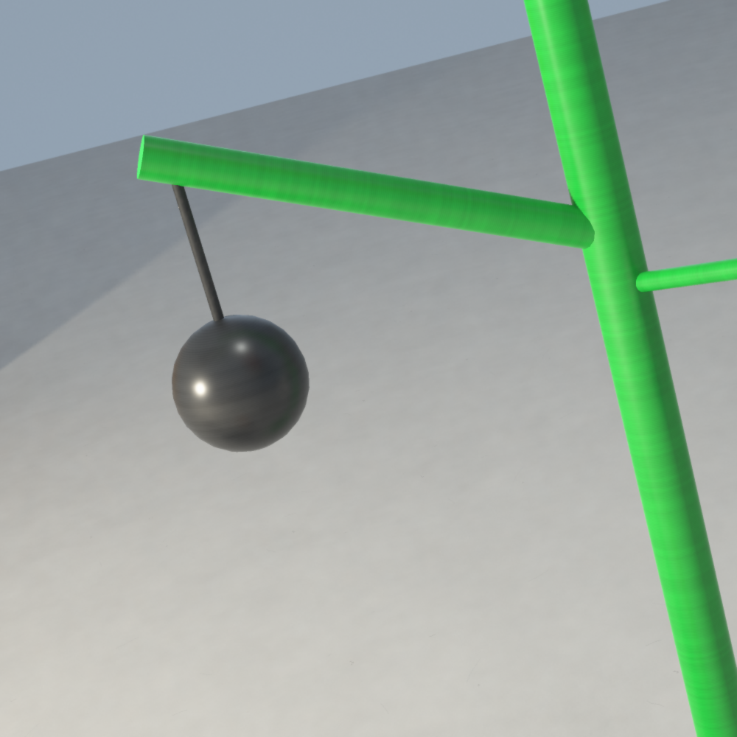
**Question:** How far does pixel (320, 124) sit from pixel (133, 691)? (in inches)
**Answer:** 115.7 inches

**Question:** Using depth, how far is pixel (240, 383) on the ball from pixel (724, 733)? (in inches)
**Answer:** 8.6 inches

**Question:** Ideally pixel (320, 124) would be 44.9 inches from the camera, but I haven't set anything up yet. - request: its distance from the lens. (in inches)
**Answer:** 151.3 inches

